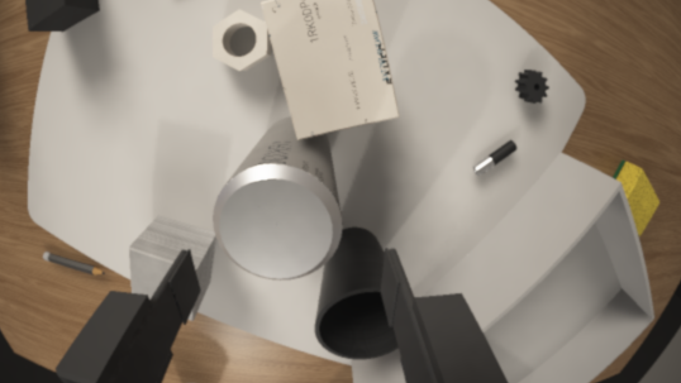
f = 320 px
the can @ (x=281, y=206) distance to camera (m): 0.117
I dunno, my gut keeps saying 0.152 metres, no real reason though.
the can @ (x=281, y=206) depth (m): 0.117
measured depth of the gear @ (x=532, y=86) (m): 0.223
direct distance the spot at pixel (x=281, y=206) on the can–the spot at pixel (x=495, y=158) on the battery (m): 0.205
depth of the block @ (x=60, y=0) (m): 0.138
